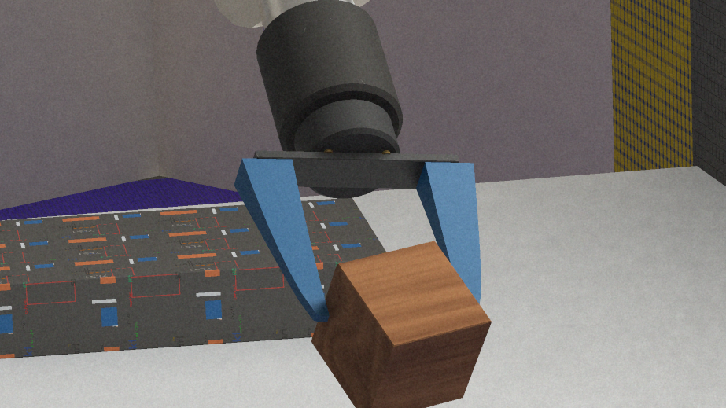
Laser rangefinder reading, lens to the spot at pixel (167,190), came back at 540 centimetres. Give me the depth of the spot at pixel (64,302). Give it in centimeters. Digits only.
198
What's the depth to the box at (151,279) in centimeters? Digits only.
199
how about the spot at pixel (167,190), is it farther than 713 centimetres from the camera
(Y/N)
N
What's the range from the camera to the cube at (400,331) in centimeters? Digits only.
149
